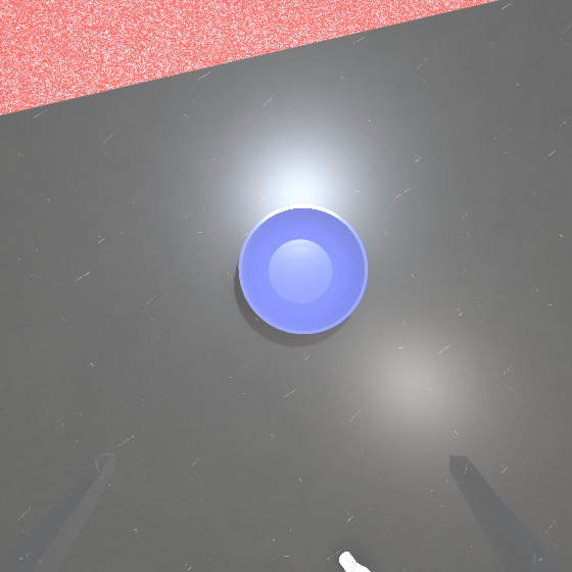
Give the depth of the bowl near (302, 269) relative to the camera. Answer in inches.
17.3
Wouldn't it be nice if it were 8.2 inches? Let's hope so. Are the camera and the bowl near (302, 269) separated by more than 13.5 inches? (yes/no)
yes
